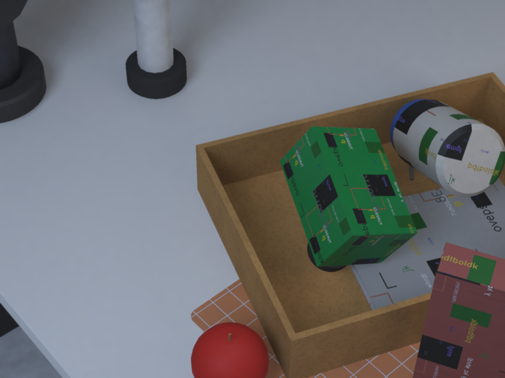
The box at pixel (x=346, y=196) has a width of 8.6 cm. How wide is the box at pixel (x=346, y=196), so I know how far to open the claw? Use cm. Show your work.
Actual size = 8.6 cm (from the question)
There's nothing to calculate: the width is 8.6 cm.
